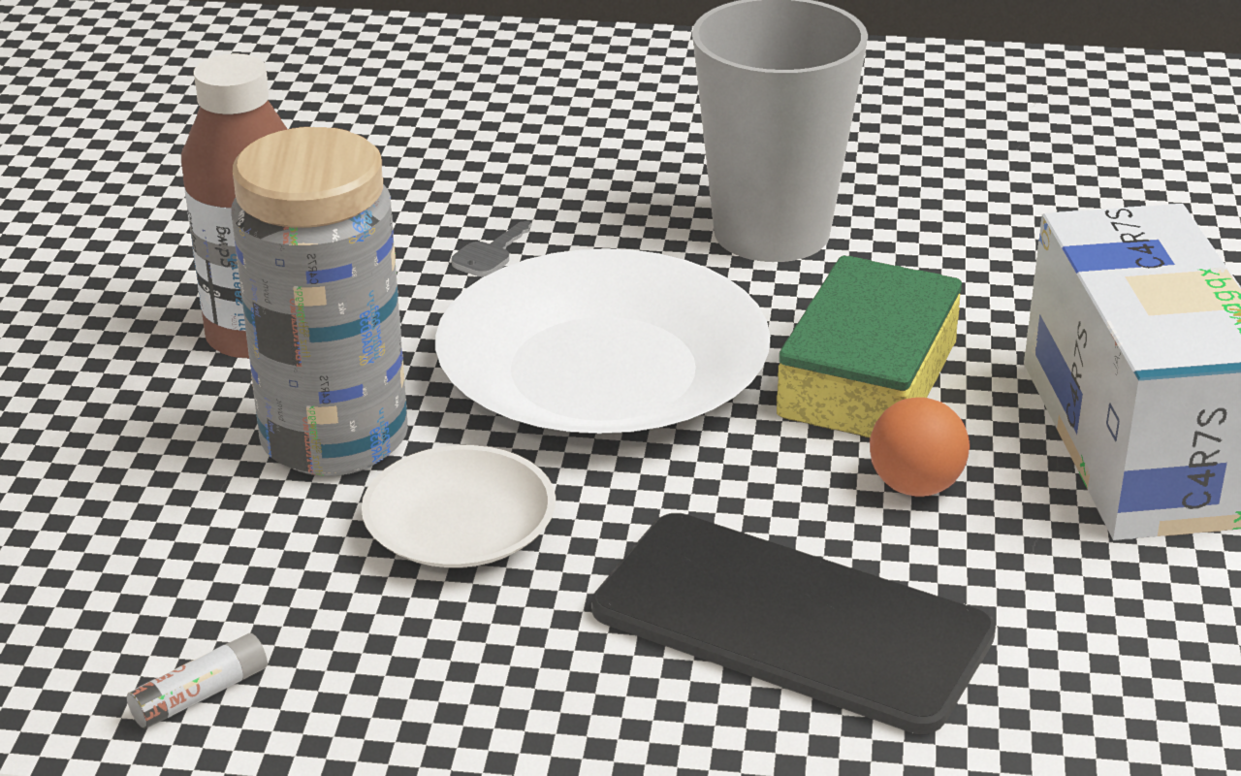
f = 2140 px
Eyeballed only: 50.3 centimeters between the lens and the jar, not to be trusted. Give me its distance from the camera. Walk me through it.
True size: about 14.1 cm
Edge pixels: (301, 127), (344, 474)
Size in the image = sqrt((344 - 301)^2 + (474 - 127)^2) = 350 px
Depth = focal length * true size / size in the image = 2140 * 14.1 / 350 = 86.2 cm
